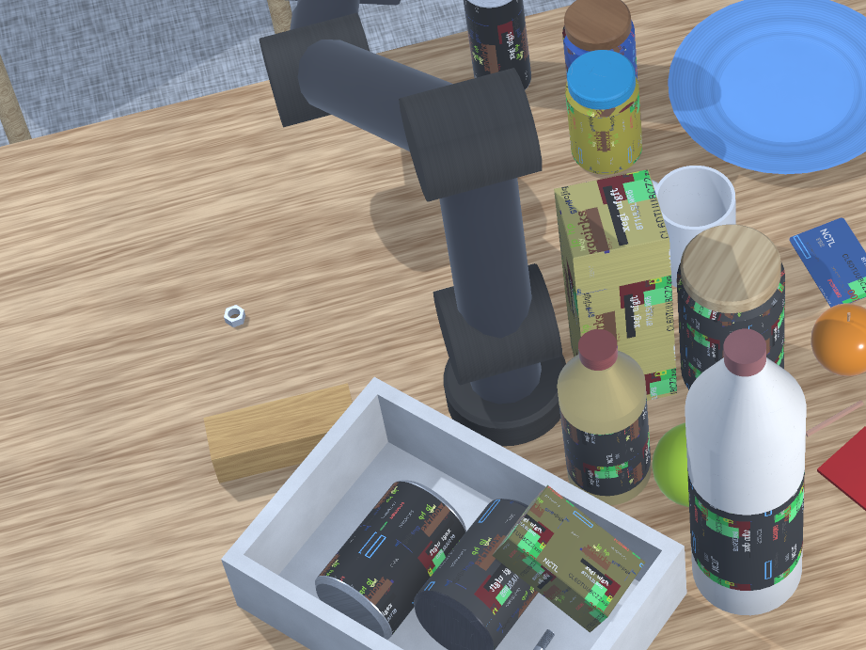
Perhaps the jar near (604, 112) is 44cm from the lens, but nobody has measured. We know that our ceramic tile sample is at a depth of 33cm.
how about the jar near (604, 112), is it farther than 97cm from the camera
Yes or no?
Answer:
yes
